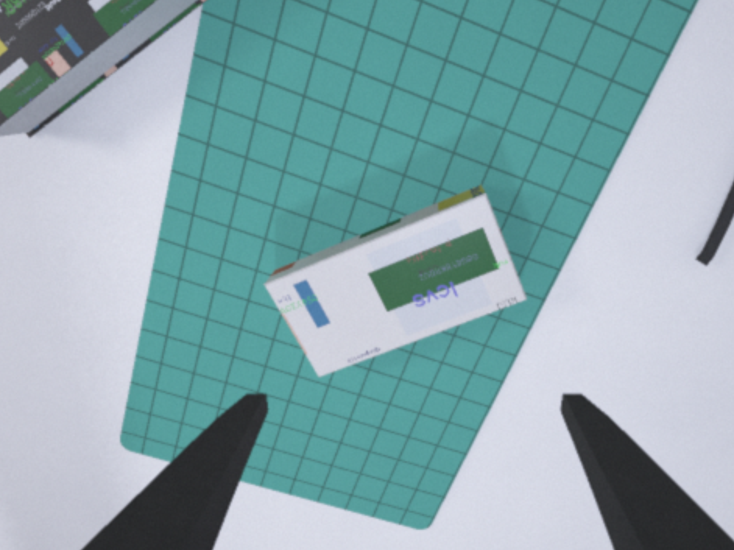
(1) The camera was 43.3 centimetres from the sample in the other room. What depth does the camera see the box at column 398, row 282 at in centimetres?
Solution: 23.6 centimetres
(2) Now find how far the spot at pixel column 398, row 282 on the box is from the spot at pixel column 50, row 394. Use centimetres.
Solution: 22.5 centimetres
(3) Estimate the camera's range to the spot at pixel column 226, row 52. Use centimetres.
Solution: 22.3 centimetres
